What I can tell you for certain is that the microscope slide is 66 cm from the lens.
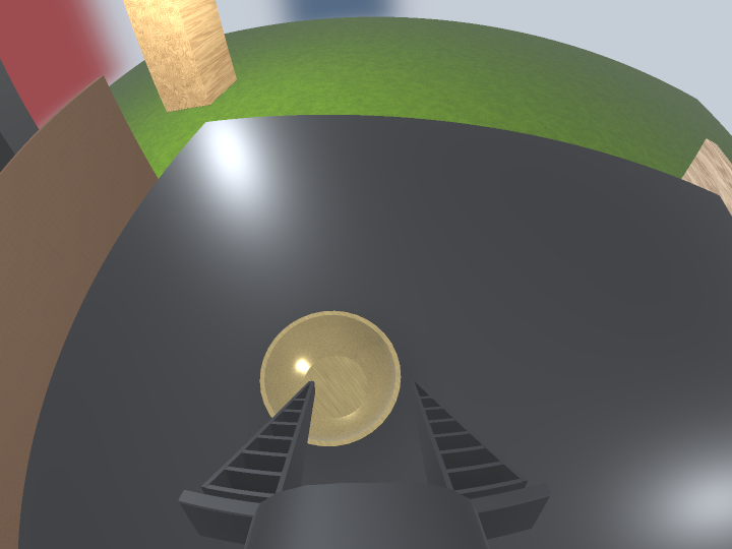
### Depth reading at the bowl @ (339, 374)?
21.6 cm.

